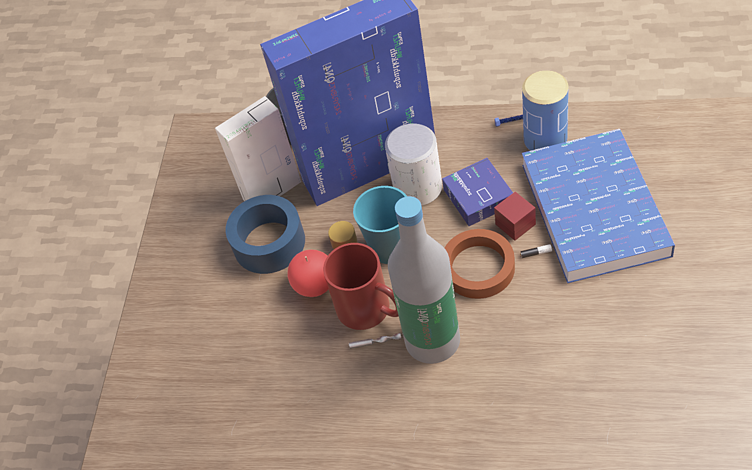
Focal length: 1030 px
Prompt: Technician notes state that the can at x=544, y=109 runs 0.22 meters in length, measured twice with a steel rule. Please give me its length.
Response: 0.22 meters.

